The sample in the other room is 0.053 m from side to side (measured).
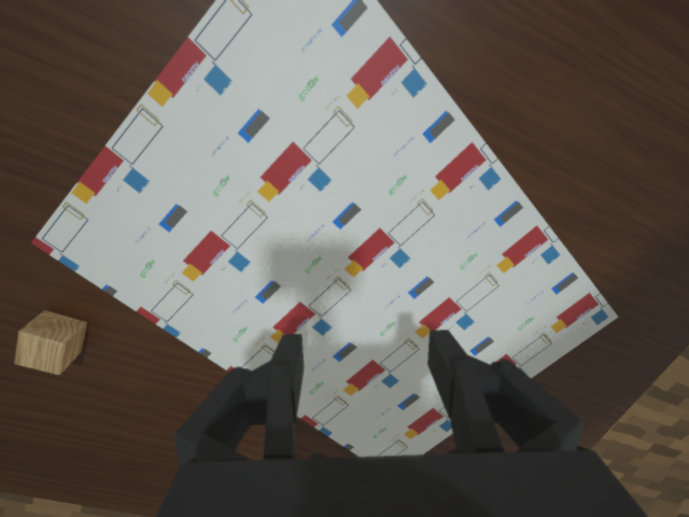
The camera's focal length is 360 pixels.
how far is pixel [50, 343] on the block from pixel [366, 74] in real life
0.217 m.
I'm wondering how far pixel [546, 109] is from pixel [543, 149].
0.02 m.
